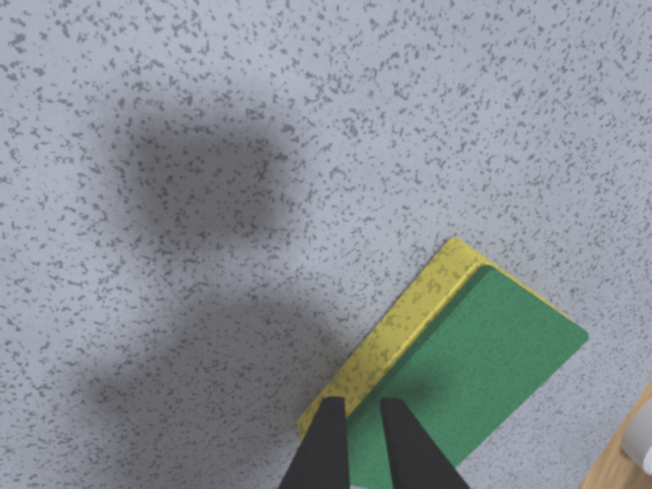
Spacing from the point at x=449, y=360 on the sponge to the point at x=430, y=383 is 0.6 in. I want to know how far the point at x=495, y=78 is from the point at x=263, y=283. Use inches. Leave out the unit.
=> 5.1
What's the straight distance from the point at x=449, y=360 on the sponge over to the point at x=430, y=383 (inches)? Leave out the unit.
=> 0.6
